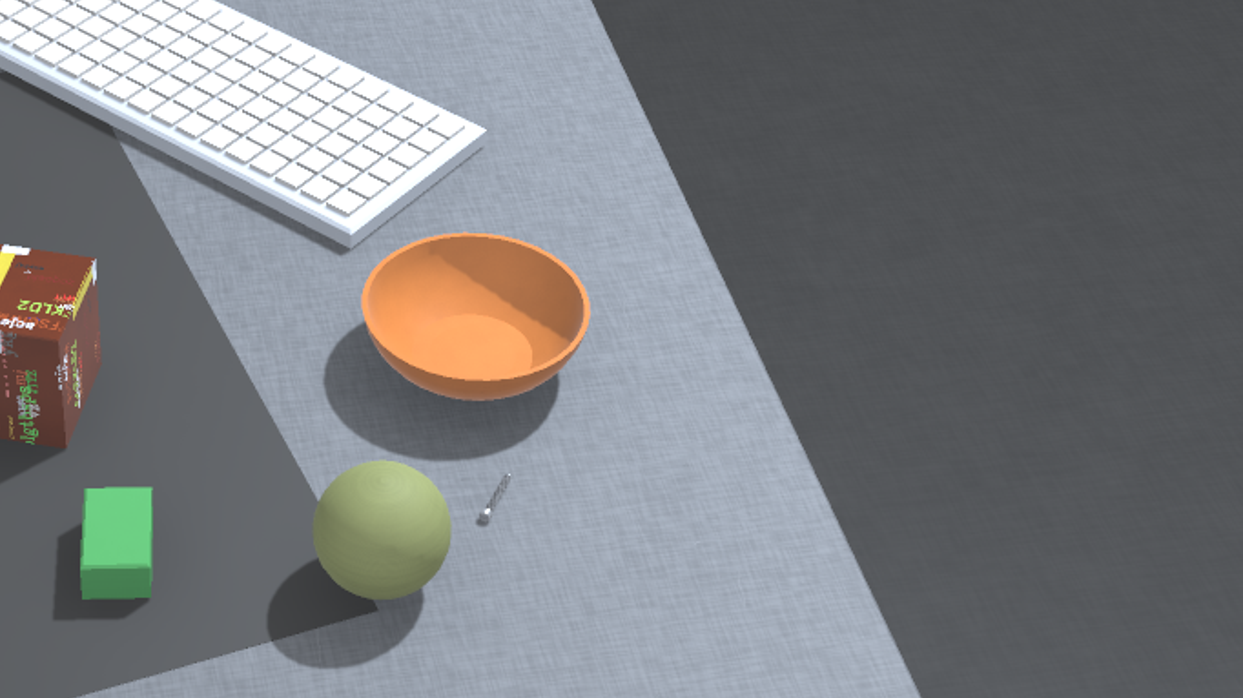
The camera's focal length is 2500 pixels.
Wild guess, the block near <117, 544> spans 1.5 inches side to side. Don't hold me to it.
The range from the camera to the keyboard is 59.8 inches.
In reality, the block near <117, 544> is 1.3 inches wide.
